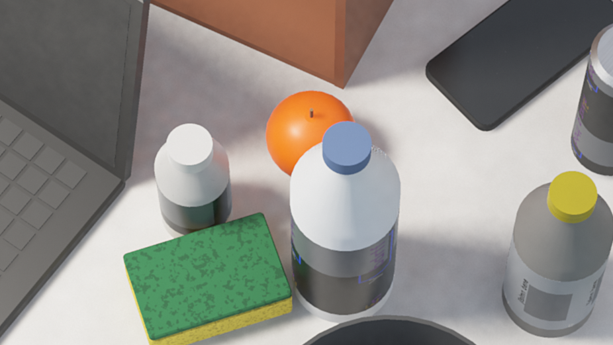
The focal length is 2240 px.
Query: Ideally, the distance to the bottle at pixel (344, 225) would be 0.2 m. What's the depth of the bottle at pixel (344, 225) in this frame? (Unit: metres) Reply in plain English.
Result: Along the camera's viewing axis, the bottle at pixel (344, 225) is 1.39 m out.
